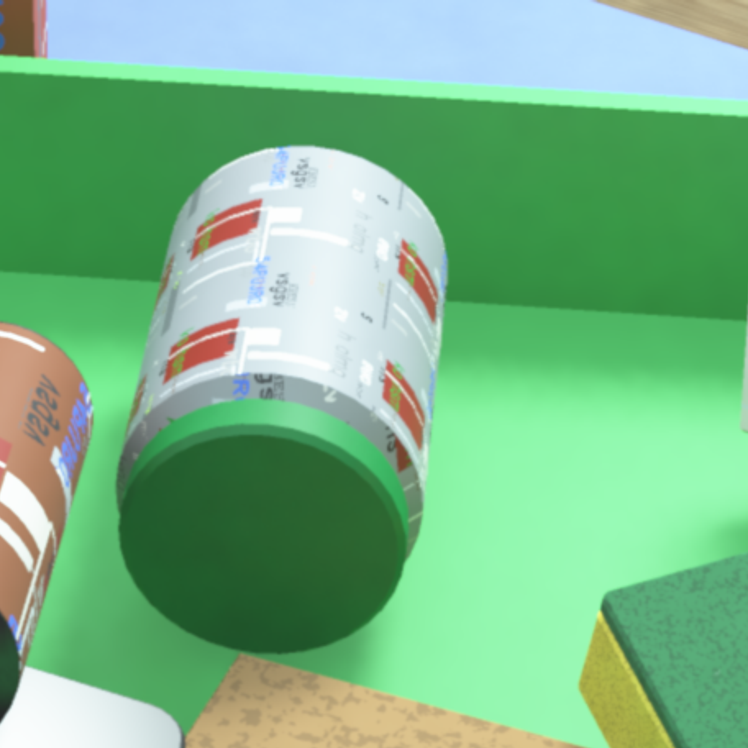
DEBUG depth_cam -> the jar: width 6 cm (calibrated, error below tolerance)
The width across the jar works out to 6 cm.
